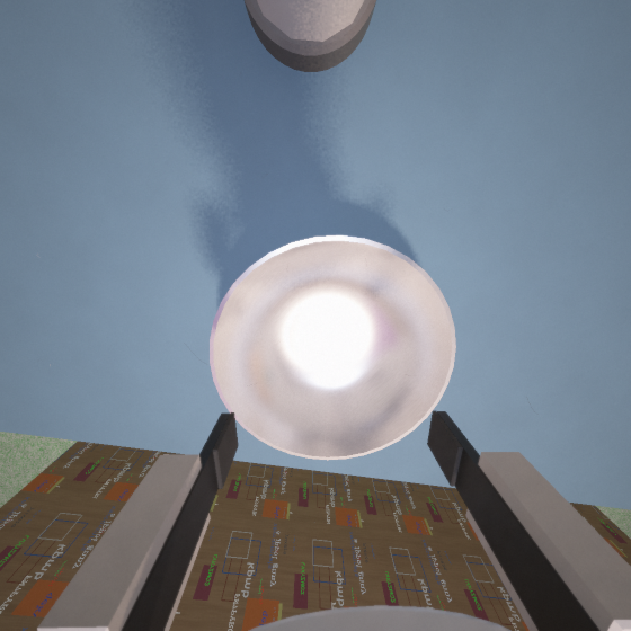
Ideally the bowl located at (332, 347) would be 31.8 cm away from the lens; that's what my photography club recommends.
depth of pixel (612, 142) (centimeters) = 19.7
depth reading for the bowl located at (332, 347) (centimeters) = 24.1
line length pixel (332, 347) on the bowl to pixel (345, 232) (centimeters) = 10.7
